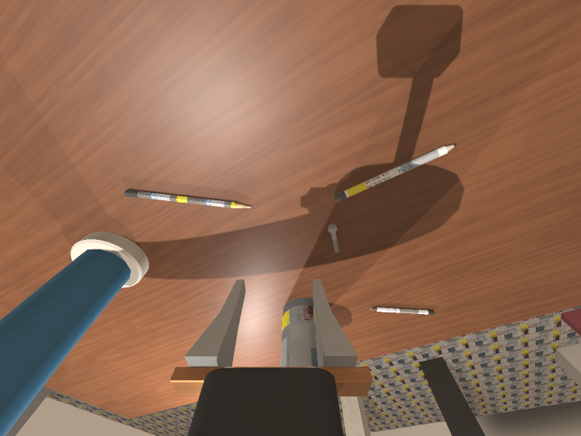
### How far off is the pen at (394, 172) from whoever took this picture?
22.8 cm.

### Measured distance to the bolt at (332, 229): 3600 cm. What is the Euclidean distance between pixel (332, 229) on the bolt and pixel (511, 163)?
20.1 cm.

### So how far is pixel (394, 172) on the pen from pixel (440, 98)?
7.5 cm.

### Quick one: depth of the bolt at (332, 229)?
That 3600 cm doesn't fit this picture. I'd estimate 26.4 cm.

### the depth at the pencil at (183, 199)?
24.9 cm.

